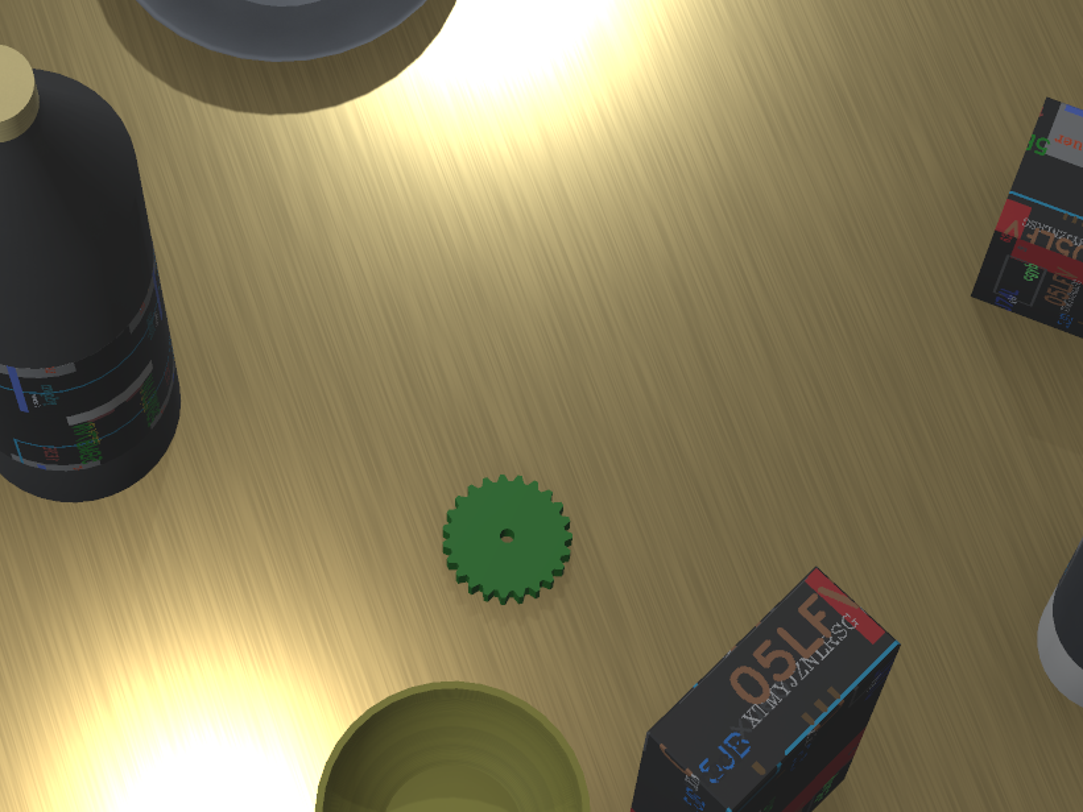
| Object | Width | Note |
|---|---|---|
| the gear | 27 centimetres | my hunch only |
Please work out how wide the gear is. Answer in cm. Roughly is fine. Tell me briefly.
Somewhere near 5 centimetres.
